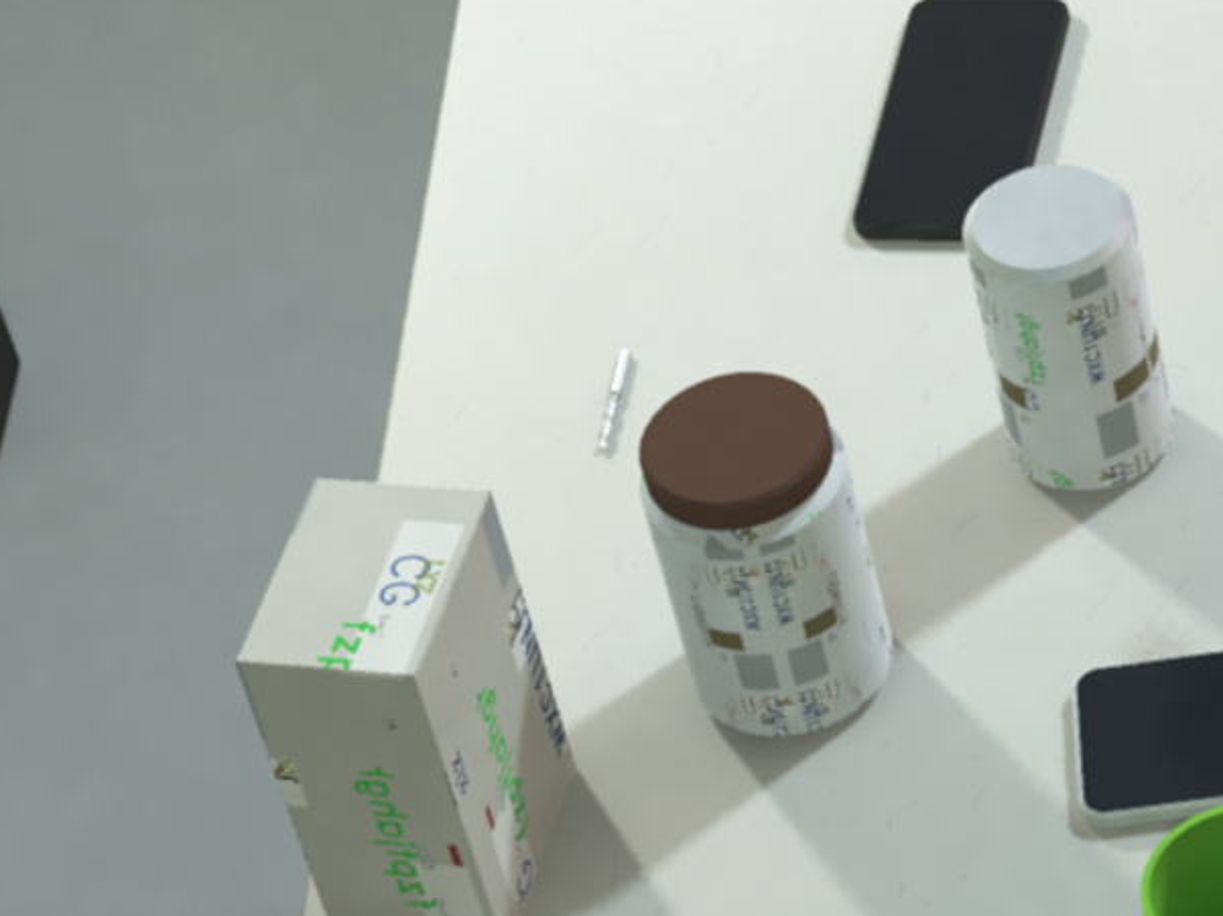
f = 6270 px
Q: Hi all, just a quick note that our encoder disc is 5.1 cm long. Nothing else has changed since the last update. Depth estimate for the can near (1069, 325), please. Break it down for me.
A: Real size ≈ 13.2 cm
Endpoints: (1035, 166), (1106, 485)
Size in the image = sqrt((1106 - 1035)^2 + (485 - 166)^2) = 327 px
Depth = focal length * real size / size in the image = 6270 * 13.2 / 327 = 253.1 cm
